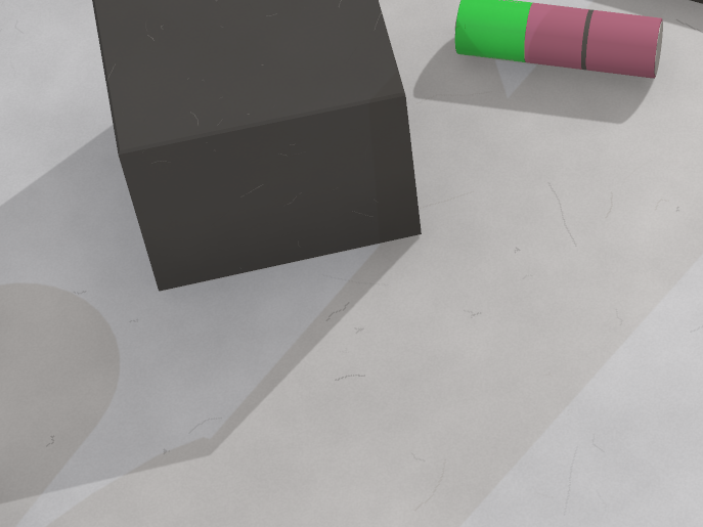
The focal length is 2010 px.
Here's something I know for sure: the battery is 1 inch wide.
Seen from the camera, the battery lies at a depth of 33.3 inches.
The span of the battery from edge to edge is 1 inch.
